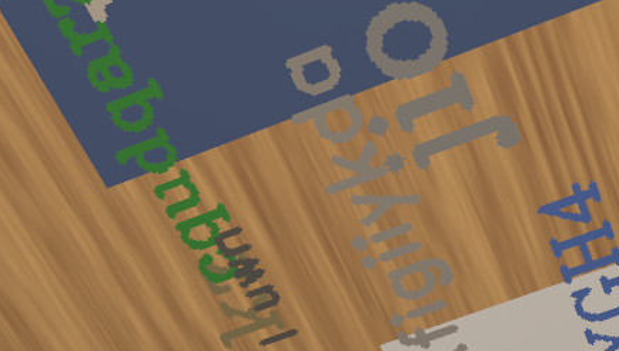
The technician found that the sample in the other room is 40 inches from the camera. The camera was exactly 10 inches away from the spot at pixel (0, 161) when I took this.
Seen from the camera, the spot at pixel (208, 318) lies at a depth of 11 inches.
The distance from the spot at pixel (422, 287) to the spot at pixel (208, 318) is 2 inches.
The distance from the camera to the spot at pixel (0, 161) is 10 inches.
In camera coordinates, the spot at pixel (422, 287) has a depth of 11 inches.
